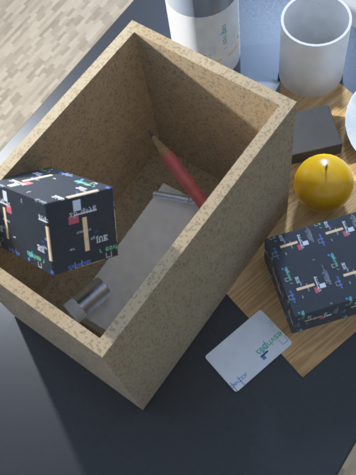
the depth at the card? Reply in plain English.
In camera coordinates, the card has a depth of 30.2 inches.

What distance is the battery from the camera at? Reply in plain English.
The camera is separated from the battery by 28.9 inches.

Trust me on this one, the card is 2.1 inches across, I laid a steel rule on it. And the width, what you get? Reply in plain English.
Measured across, the card comes to 2.1 inches.

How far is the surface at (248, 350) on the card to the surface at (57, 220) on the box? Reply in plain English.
Between the surface at (248, 350) on the card and the surface at (57, 220) on the box, the distance is 12.2 inches.

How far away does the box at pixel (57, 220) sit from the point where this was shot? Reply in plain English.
The box at pixel (57, 220) has a depth from the camera of 22.6 inches.

